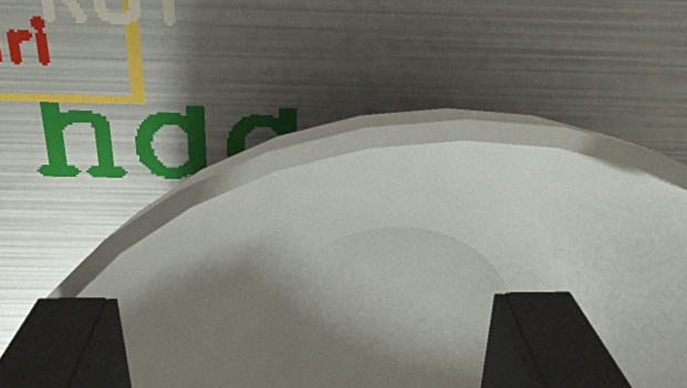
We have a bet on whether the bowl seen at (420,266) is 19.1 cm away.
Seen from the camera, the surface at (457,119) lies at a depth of 8.7 cm.
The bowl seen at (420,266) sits 15.8 cm from the camera.
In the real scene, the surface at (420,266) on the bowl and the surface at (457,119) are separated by 7.7 cm, point to point.
